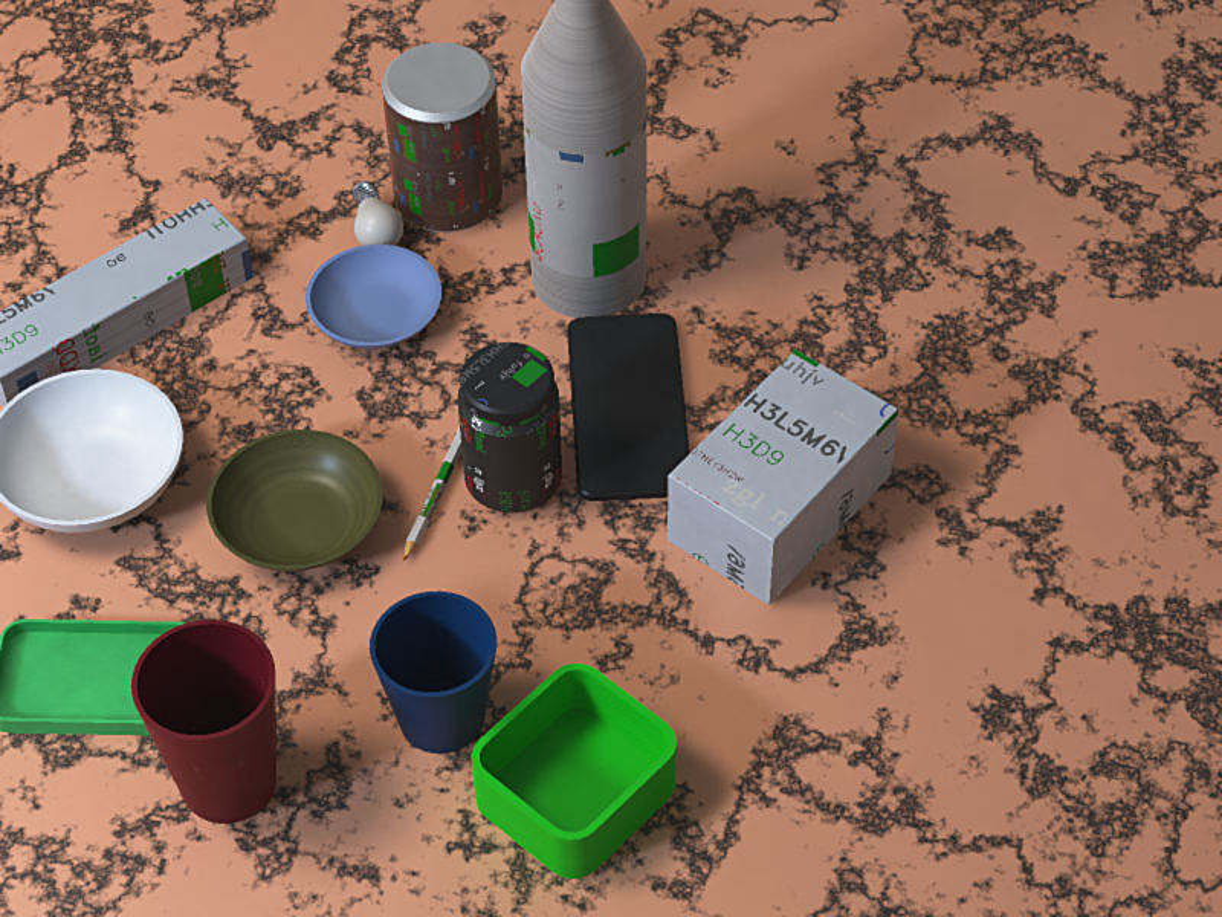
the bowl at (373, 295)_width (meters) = 0.09
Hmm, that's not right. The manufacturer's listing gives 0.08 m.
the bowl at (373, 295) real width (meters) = 0.08
